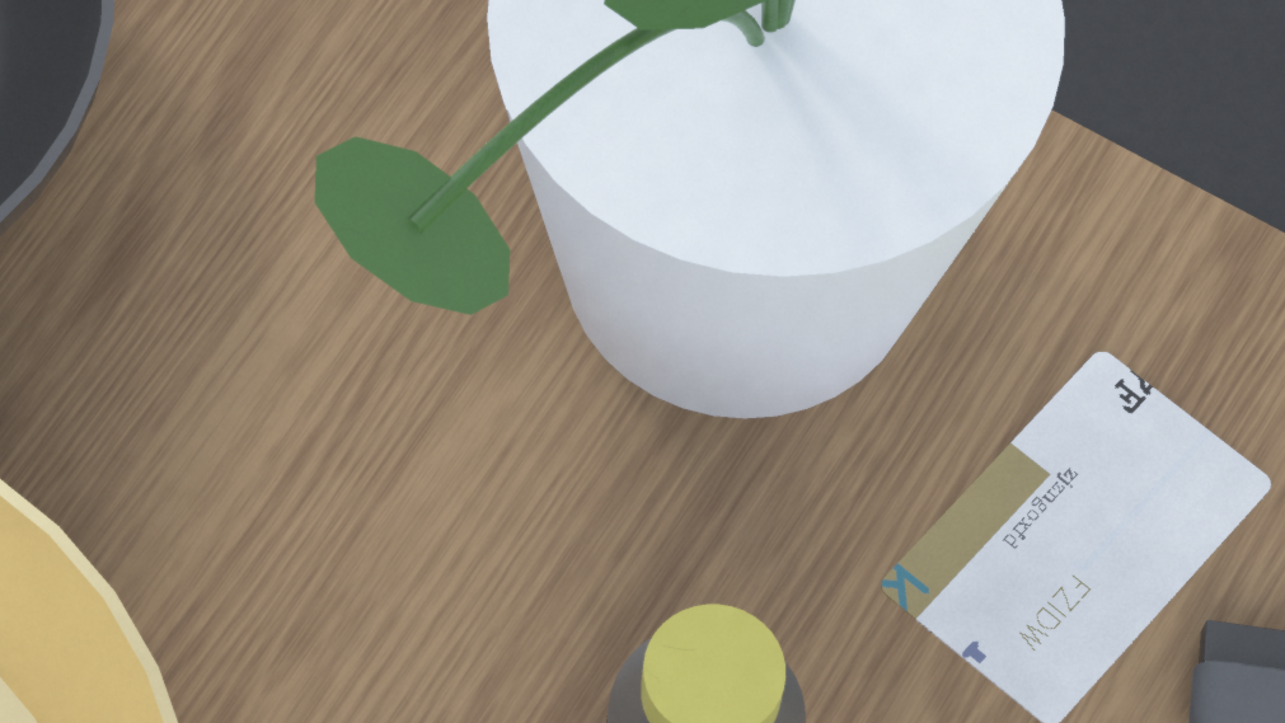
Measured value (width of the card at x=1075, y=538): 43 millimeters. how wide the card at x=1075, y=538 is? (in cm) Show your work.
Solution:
Actual span = 4.3 cm, as given
So the width is 4.3 cm.
